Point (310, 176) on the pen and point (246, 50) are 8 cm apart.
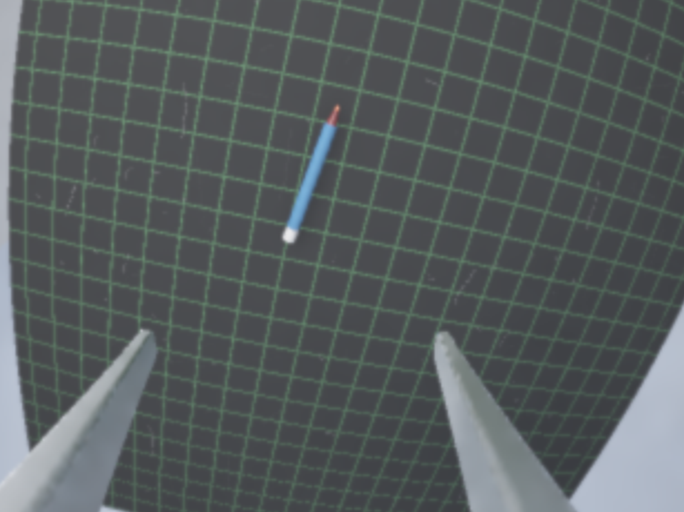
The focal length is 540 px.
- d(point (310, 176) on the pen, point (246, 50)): 8 cm
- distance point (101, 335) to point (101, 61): 19 cm
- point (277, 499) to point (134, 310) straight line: 20 cm
